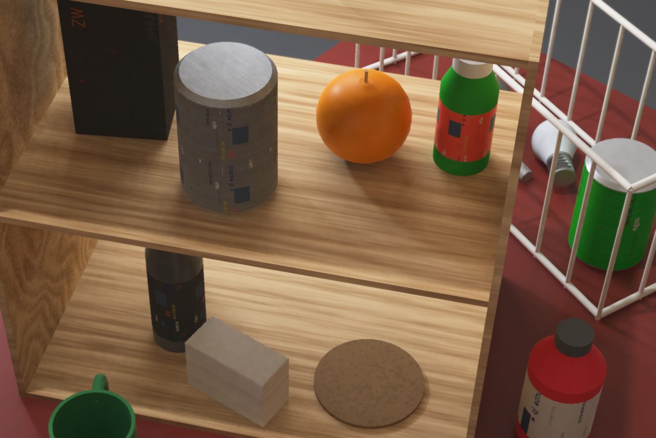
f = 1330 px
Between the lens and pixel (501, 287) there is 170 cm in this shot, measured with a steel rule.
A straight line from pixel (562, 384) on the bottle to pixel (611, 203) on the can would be 30.6 cm long.
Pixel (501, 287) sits 170 cm from the camera.
